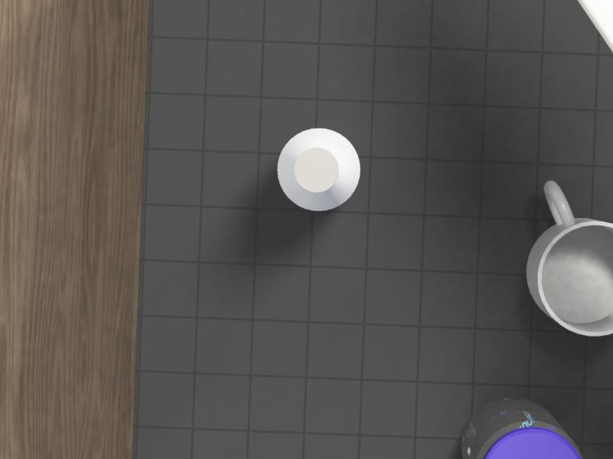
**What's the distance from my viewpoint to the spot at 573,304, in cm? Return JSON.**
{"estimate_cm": 131.5}

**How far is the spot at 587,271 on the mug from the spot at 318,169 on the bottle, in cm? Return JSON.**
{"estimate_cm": 32.3}

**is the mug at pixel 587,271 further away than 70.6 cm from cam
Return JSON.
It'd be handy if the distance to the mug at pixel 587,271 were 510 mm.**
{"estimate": true}

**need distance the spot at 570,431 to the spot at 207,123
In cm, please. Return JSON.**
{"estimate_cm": 38.6}

